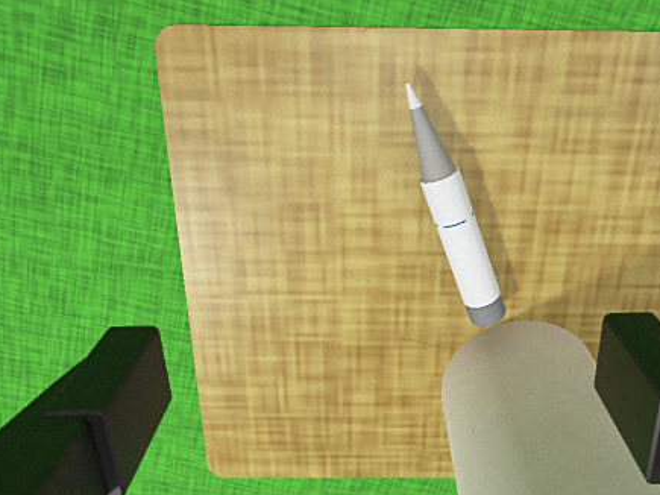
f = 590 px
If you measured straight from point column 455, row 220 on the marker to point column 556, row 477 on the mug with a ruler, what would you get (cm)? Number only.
9.7
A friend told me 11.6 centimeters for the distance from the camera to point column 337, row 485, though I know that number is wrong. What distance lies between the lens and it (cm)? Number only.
31.1
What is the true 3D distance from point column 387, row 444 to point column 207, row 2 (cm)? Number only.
21.7
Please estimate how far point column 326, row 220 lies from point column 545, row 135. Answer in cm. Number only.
9.6
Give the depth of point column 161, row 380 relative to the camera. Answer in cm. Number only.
12.3
